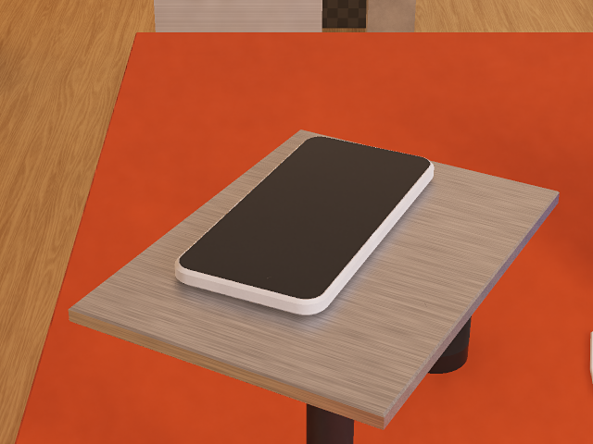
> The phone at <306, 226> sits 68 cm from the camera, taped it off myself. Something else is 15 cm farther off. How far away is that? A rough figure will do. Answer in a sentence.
Going by the figure you gave, it's 83 cm.
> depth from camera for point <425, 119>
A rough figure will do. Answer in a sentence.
The distance between the lens and point <425, 119> is 149 cm.
